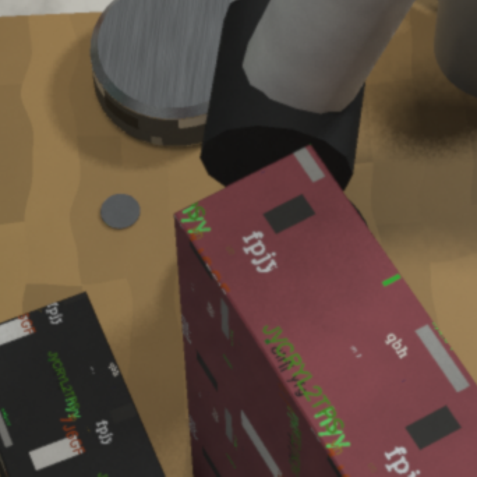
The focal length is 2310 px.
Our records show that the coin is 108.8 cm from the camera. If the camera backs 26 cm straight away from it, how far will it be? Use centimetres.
134.8 cm
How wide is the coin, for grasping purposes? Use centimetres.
1.8 cm
